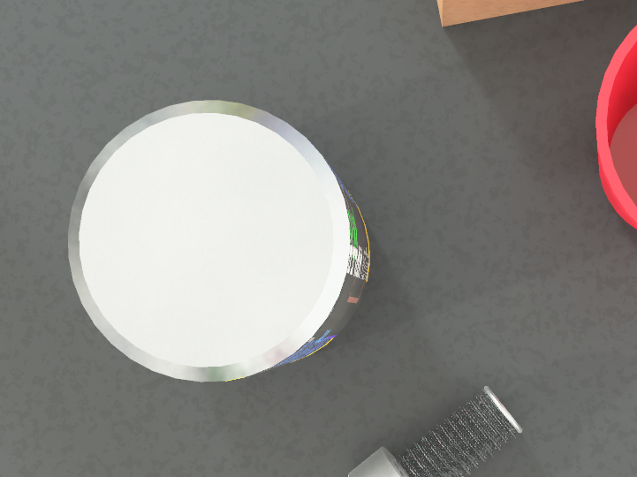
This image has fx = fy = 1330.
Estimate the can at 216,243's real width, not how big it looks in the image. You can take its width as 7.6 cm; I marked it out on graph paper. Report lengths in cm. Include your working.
Actual span ≈ 7.6 cm (given)
No estimate is needed, so the answer is 7.6 cm.
